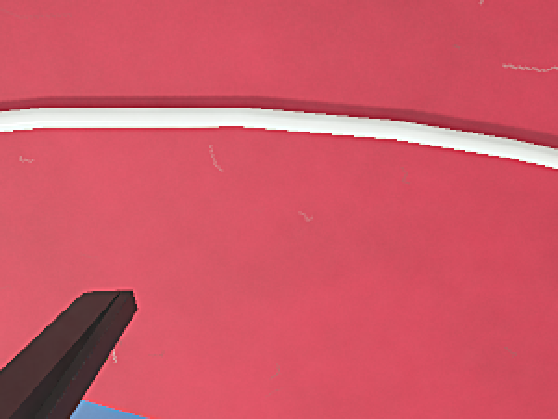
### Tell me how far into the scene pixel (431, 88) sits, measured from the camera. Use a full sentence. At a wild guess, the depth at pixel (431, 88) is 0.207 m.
In camera coordinates, pixel (431, 88) has a depth of 0.17 m.

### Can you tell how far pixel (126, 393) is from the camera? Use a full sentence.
The camera is separated from pixel (126, 393) by 0.25 m.

